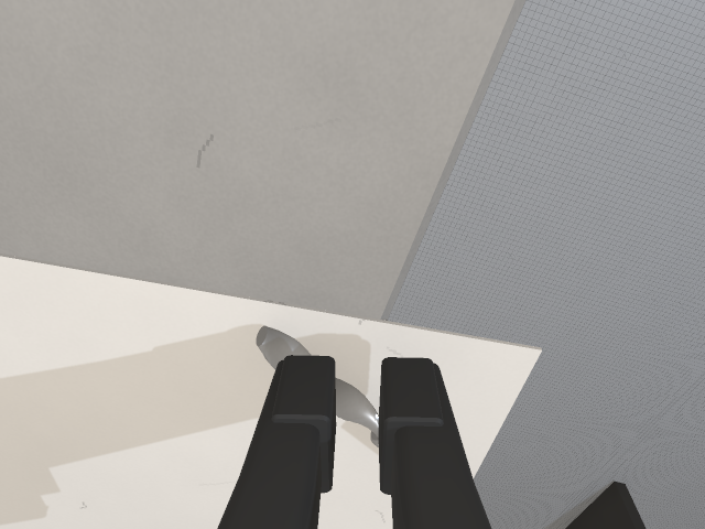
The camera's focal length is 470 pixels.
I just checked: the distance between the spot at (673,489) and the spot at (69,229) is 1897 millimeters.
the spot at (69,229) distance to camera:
106 millimeters.
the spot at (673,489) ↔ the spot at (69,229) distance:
1897 millimeters.
